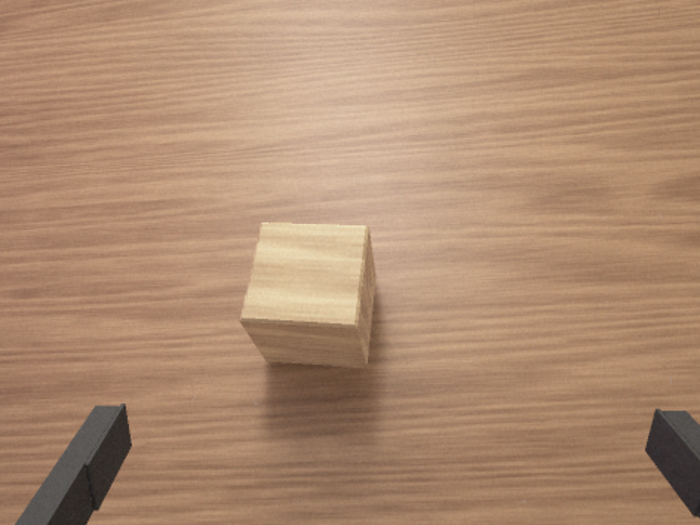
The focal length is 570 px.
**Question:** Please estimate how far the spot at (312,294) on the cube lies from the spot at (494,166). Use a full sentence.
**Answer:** Taking depth into account, the spot at (312,294) on the cube and the spot at (494,166) are 11cm apart.

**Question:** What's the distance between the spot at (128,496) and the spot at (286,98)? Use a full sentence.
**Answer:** The vector from the spot at (128,496) to the spot at (286,98) has a length of 18.7cm.

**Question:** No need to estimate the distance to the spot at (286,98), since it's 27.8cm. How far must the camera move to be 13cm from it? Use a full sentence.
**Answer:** That comes to 14.8cm.

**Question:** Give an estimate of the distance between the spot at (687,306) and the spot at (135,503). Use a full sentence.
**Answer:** As the crow flies, the spot at (687,306) to the spot at (135,503) is 20.3cm.

